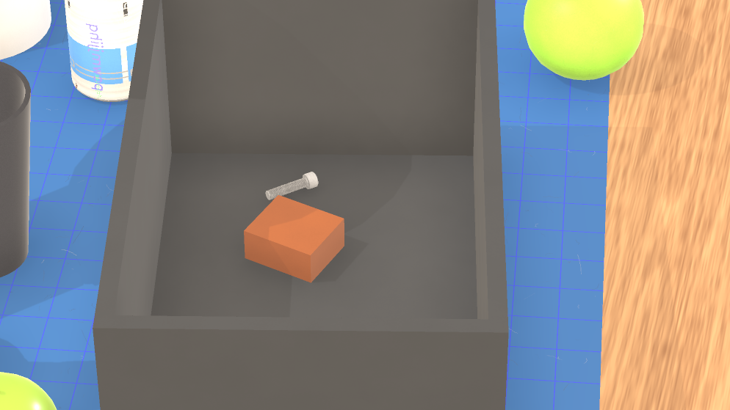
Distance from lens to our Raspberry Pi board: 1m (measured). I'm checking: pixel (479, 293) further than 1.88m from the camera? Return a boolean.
False
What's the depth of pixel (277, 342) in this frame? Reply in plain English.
1.21m or so.
